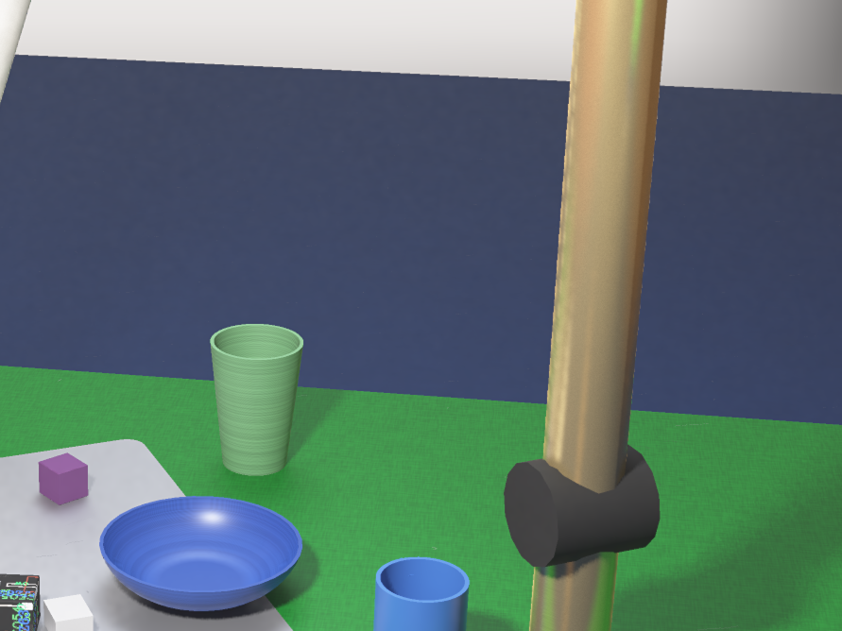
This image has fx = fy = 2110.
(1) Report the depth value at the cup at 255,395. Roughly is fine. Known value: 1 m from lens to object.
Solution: 1 m
